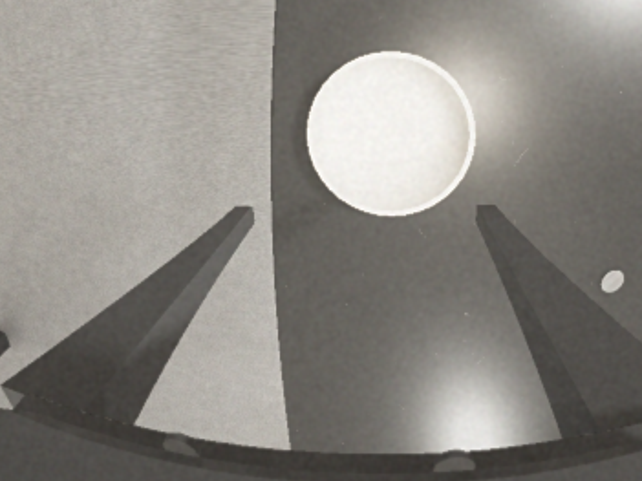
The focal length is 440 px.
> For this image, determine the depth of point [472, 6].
The depth is 8.1 inches.
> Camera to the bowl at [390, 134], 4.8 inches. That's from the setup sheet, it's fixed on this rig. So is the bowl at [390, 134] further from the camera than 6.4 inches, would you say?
nope
